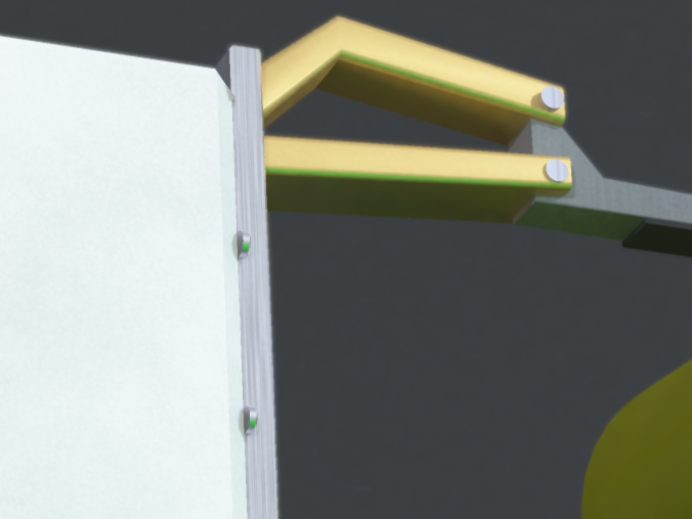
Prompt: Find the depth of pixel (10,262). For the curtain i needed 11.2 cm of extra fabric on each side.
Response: 102.6 cm

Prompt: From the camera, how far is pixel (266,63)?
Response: 107.4 cm

